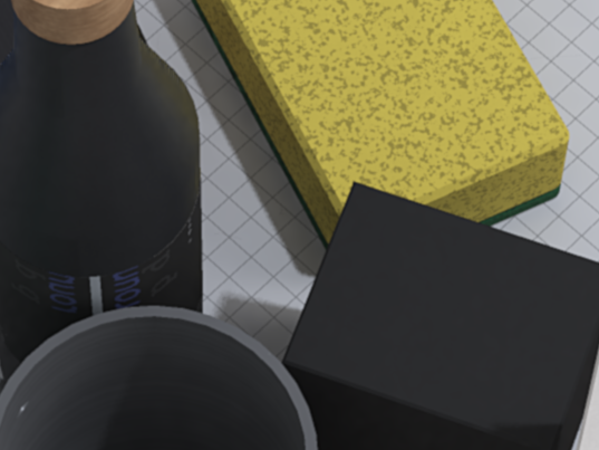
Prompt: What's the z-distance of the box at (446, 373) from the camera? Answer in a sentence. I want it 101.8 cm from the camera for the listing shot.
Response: The z-distance from the camera to the box at (446, 373) is 96.3 cm.

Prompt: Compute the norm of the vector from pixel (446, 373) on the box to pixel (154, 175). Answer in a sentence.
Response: Going straight from pixel (446, 373) on the box to pixel (154, 175) covers 10 cm.

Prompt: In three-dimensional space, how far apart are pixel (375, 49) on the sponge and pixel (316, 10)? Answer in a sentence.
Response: Between pixel (375, 49) on the sponge and pixel (316, 10), the distance is 2.2 cm.

